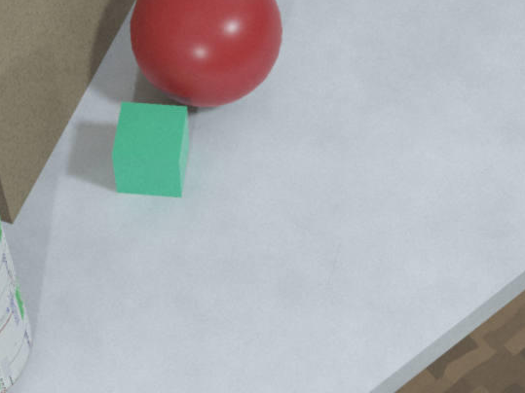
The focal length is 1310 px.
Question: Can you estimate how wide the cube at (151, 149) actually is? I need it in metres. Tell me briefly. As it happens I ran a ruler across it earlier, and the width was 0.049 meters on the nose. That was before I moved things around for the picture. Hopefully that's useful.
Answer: Using the given value, 0.049 m.

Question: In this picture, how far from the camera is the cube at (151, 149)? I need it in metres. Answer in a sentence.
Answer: The depth is 0.858 m.

